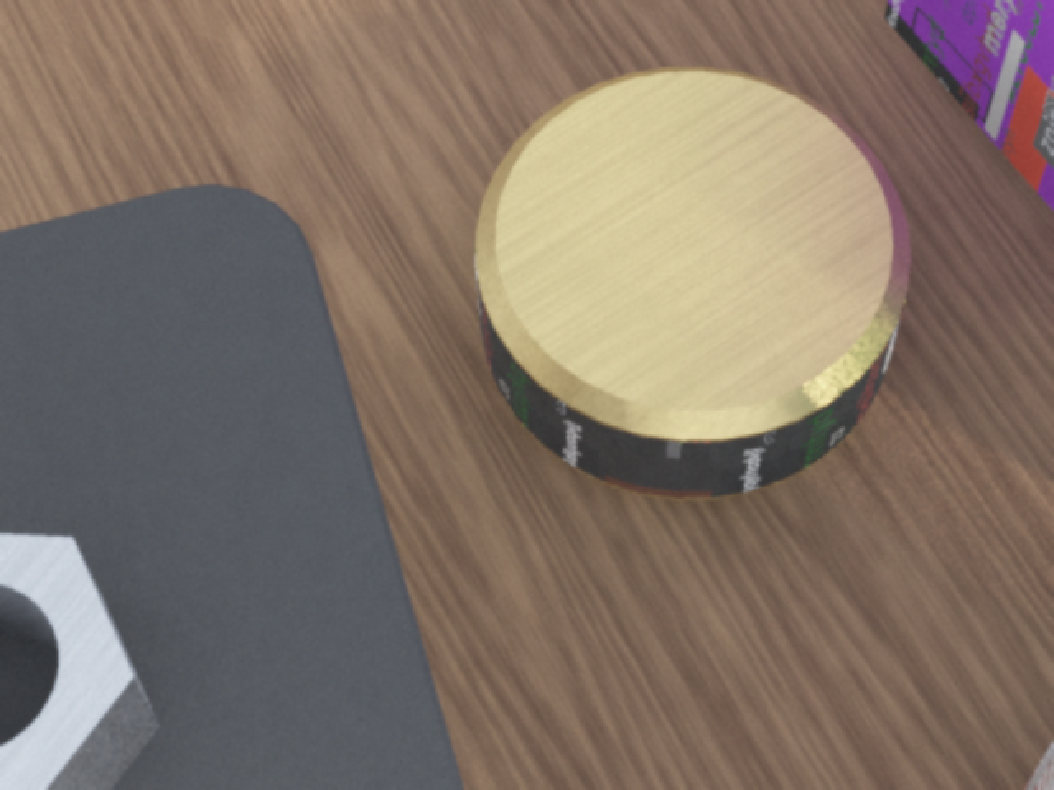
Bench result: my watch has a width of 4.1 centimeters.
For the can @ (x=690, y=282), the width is 8.3 centimeters.
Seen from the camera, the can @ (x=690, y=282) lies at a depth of 42.4 centimeters.
